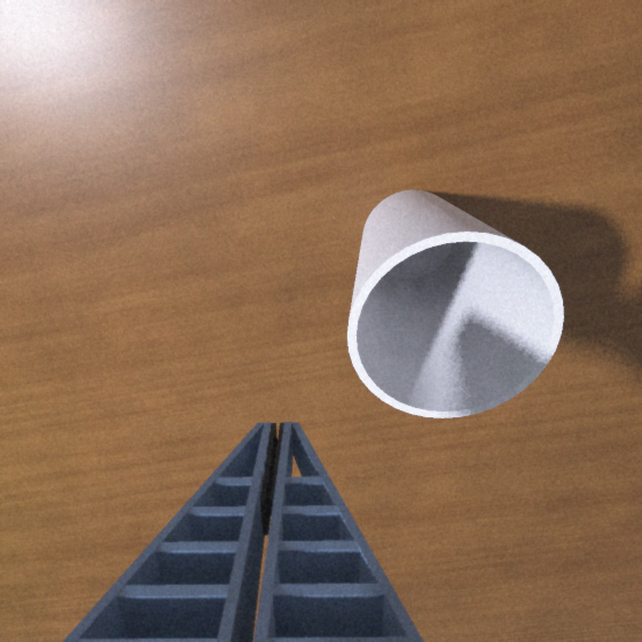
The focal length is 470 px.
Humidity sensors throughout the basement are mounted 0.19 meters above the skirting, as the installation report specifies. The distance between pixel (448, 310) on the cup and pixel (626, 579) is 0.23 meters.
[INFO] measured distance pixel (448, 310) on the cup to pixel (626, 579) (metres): 0.23
